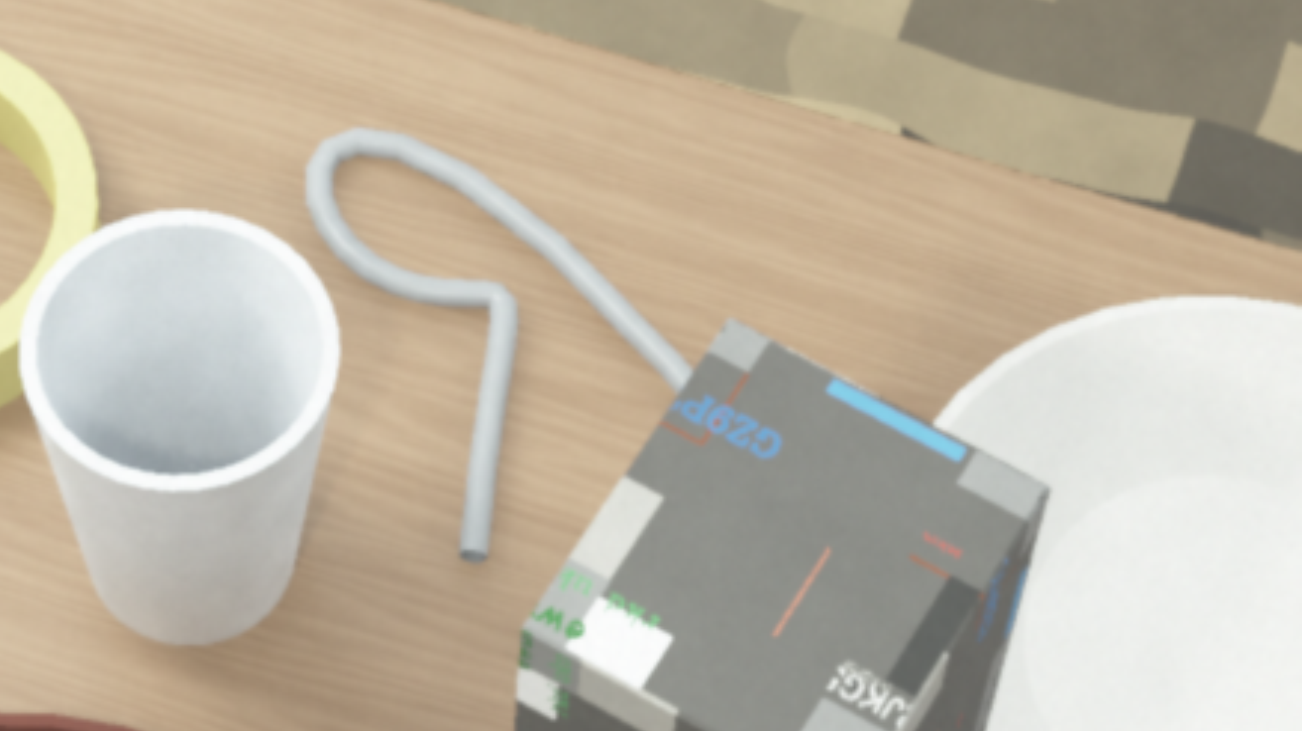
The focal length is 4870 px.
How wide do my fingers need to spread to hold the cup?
about 6.1 cm

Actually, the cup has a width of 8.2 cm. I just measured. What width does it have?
8.2 cm

